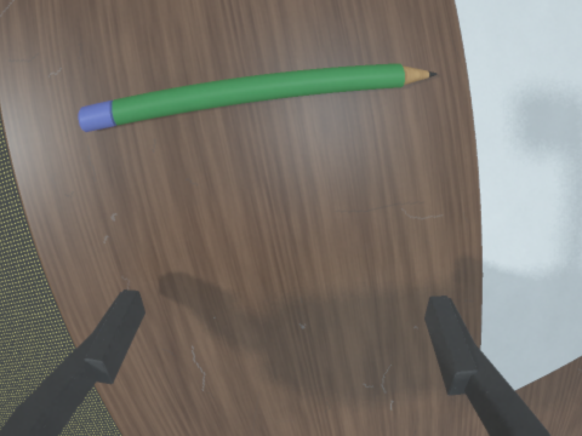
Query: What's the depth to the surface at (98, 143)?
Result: The surface at (98, 143) sits 147 millimetres from the camera.
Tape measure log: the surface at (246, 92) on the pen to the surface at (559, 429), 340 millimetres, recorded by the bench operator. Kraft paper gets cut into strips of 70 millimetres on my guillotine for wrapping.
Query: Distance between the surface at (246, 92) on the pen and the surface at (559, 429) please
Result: In the real scene, the surface at (246, 92) on the pen and the surface at (559, 429) are separated by 340 millimetres, point to point.
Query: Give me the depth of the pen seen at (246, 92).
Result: Seen from the camera, the pen seen at (246, 92) lies at a depth of 143 millimetres.
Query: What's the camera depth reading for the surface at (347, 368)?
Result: The surface at (347, 368) sits 190 millimetres from the camera.
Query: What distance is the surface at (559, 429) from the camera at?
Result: Measured from the camera, the surface at (559, 429) is 243 millimetres away.
